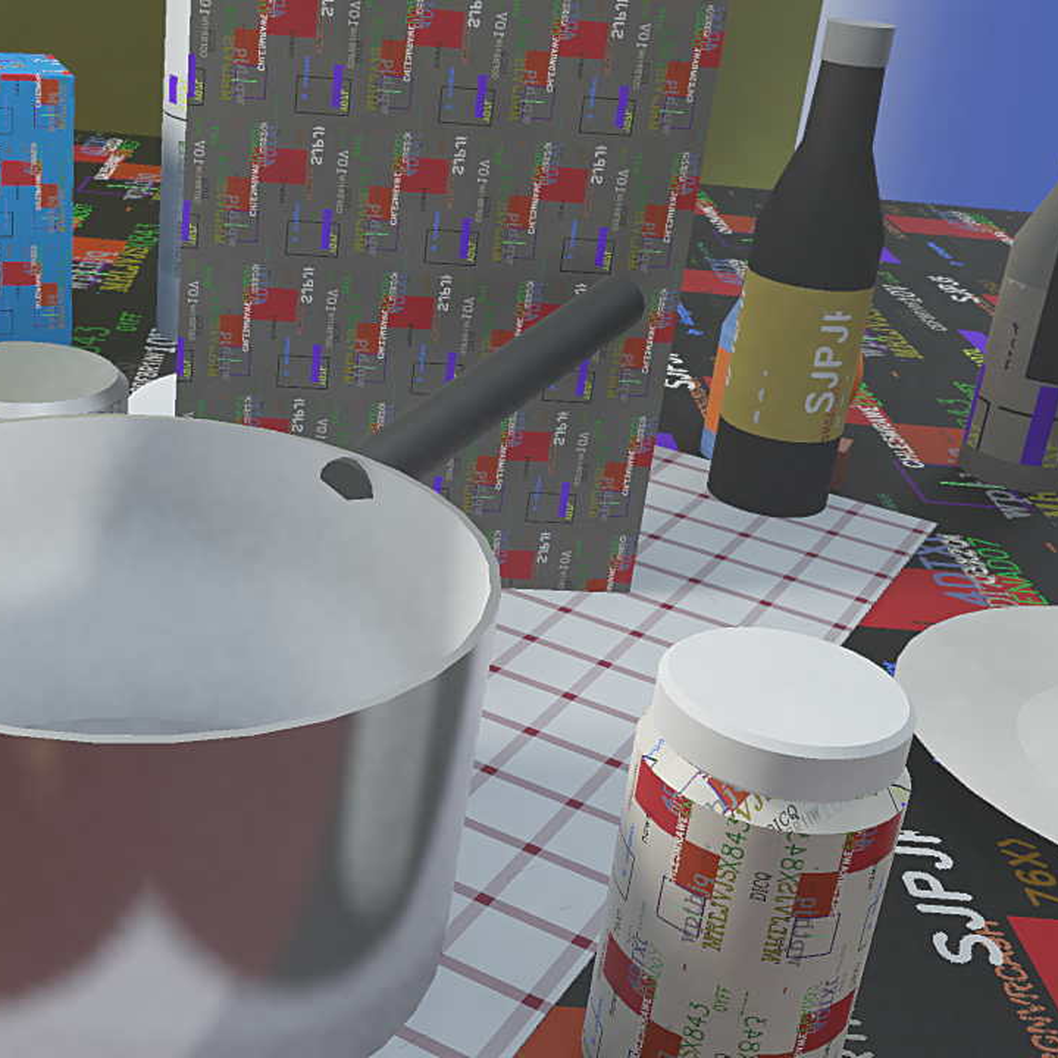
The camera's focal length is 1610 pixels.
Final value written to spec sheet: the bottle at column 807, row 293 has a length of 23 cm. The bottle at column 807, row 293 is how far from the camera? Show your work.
Physical size = 23.0 cm (as stated)
Endpoints: (759, 513), (865, 20)
Size in the image = √((865 - 759)² + (513 - 20)²) = 504 px
Distance = focal length × physical size / size in the image = 1610 × 23.0 / 504 = 73.5 cm
